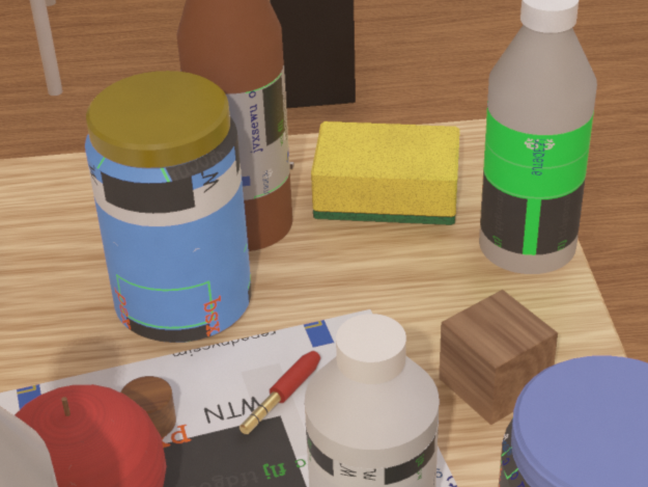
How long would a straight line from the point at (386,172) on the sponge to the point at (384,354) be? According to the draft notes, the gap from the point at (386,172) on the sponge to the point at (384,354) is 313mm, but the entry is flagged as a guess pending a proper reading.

263mm

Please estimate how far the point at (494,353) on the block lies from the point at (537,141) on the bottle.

128mm

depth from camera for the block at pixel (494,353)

633mm

